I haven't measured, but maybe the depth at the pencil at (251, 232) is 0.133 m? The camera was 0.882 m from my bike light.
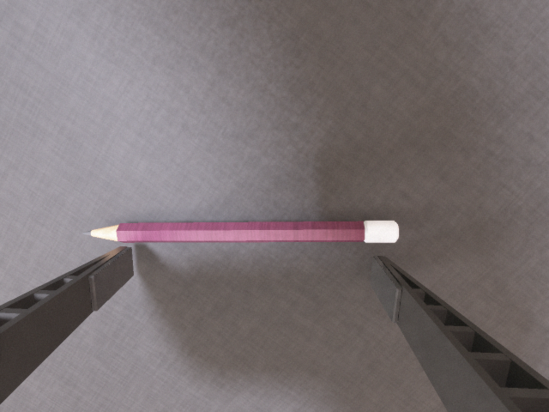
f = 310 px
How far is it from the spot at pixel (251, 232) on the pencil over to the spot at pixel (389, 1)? 0.094 m.
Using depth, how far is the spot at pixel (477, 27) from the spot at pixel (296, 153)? 0.074 m.
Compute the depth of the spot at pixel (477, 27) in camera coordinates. 0.107 m.
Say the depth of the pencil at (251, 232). 0.121 m.
